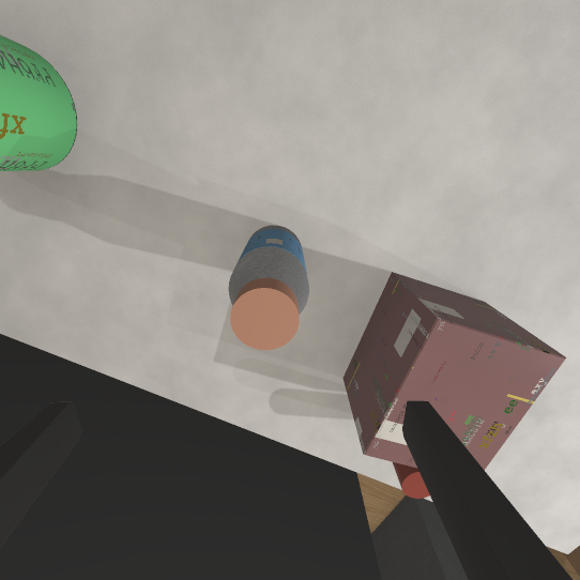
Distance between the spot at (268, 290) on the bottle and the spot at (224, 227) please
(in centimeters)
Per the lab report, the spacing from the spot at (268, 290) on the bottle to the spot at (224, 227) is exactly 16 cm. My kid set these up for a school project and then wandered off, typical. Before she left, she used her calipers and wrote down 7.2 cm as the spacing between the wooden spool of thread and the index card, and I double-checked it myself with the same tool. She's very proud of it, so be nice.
16 cm
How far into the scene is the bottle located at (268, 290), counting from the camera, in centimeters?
Around 17.9 cm
